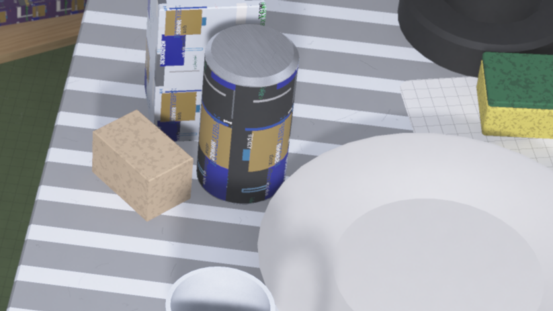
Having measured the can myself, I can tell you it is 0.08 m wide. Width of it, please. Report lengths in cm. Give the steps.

Real size ≈ 8.0 cm (your figure)
No estimate is needed, so the answer is 8.0 cm.
